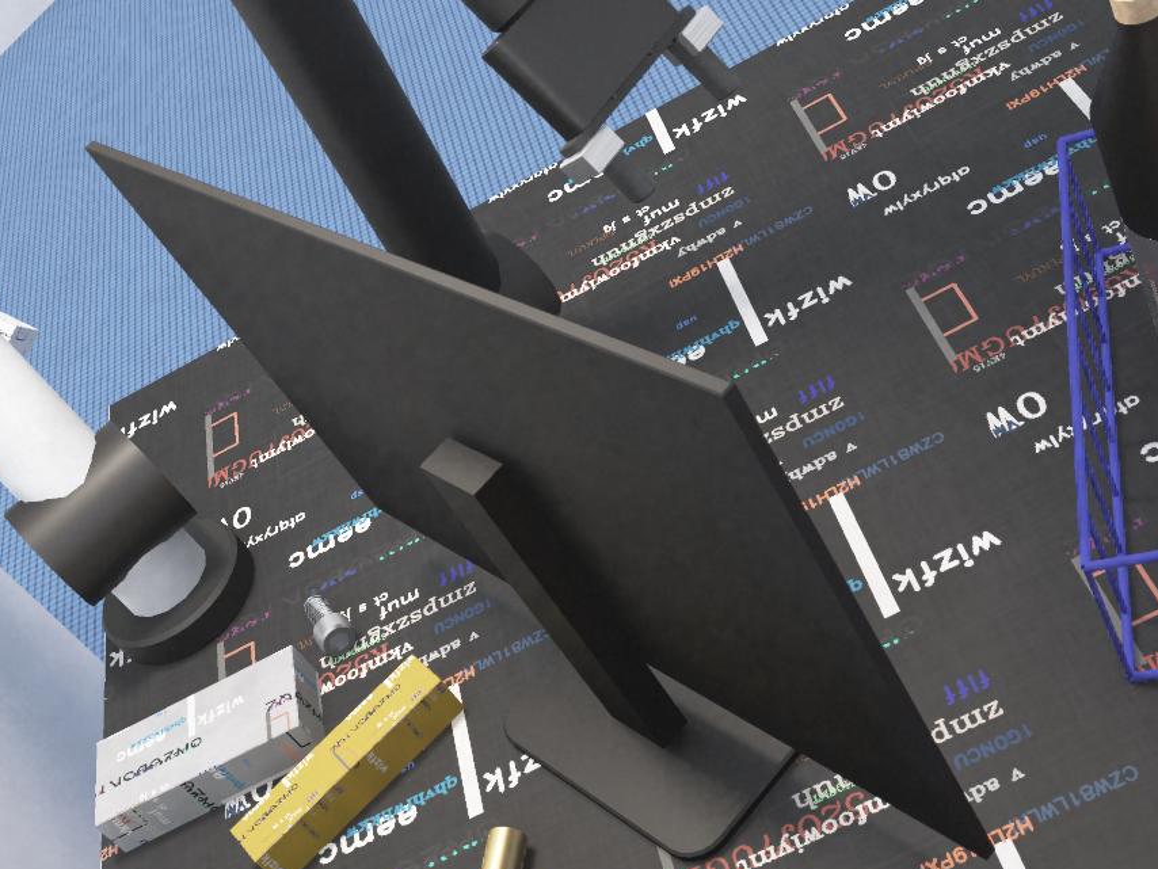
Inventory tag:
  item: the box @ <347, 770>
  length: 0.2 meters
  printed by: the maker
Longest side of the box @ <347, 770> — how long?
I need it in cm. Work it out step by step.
Real span ≈ 20.0 cm (from the question)
There's nothing to calculate: the length is 20.0 cm.
